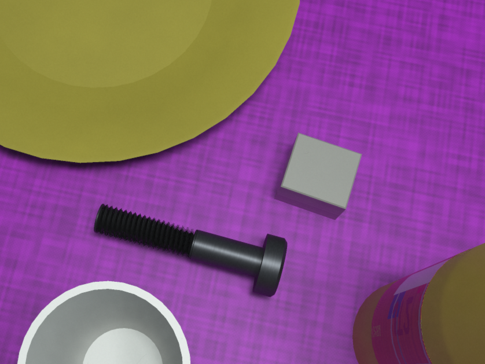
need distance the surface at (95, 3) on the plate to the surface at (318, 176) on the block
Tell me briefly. Around 167 mm, point to point.
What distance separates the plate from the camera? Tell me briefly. That's 436 mm.
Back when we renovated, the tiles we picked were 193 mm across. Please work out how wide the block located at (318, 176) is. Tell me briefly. 35 mm or so.
